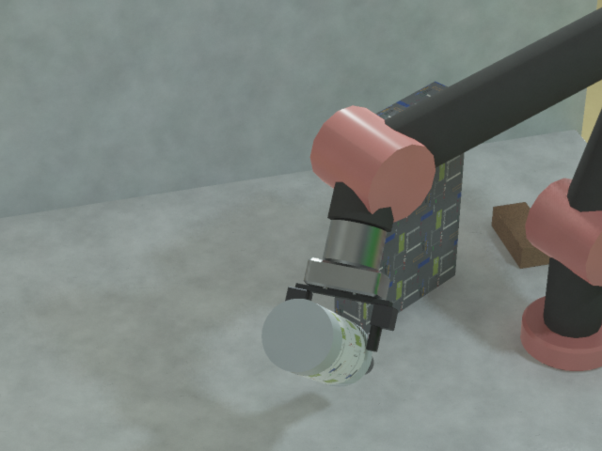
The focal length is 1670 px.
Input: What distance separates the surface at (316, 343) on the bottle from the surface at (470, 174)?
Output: approximately 84 cm
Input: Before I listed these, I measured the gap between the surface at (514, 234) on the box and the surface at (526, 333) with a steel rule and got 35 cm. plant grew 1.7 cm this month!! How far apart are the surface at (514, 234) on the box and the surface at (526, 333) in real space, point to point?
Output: 35 cm
